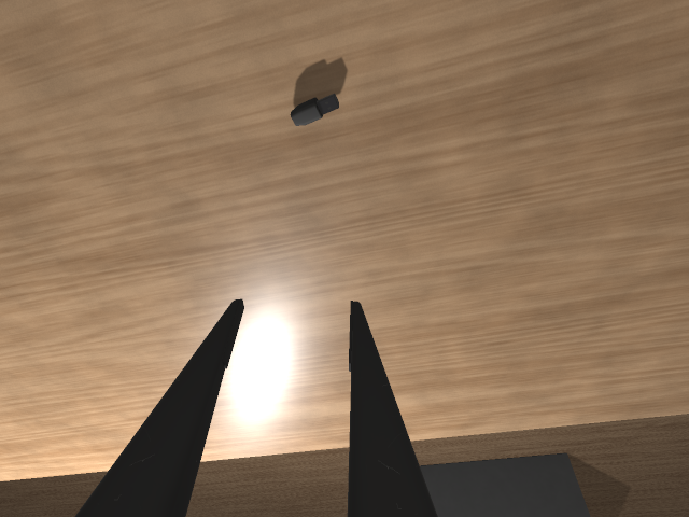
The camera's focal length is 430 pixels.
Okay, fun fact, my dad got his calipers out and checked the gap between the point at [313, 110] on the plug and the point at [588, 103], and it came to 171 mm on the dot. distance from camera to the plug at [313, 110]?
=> around 261 mm
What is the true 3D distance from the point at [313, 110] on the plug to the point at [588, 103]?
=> 171 mm
